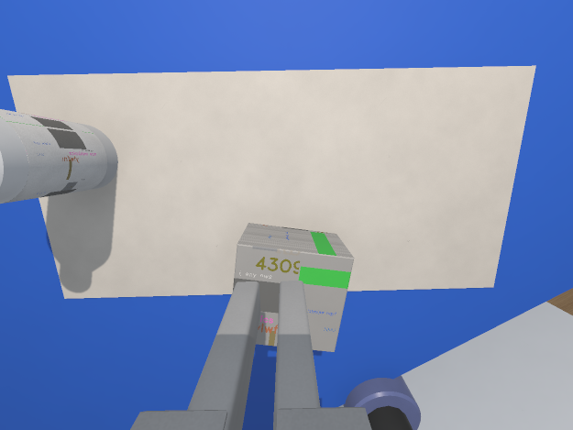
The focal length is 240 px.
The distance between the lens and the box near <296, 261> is 19cm.
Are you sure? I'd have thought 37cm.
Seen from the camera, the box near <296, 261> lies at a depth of 19cm.
